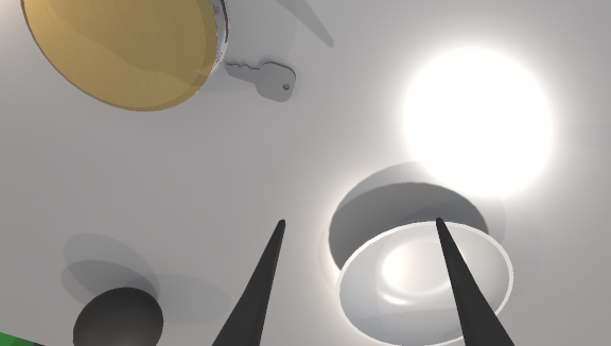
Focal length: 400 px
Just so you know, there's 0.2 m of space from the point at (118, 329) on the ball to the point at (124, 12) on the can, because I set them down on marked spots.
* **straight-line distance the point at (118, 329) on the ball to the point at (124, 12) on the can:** 0.2 m
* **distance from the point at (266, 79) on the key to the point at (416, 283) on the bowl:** 0.19 m
